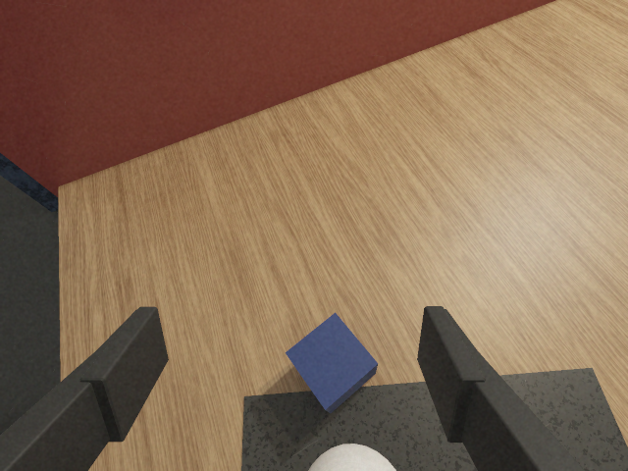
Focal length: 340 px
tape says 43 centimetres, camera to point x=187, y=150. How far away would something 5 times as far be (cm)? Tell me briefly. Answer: That would be 215 centimetres.
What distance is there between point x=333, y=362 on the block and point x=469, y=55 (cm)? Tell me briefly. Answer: As the crow flies, point x=333, y=362 on the block to point x=469, y=55 is 43.8 centimetres.
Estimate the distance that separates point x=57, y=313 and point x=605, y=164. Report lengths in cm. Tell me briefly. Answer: From point x=57, y=313 to point x=605, y=164 it is 139.1 centimetres.
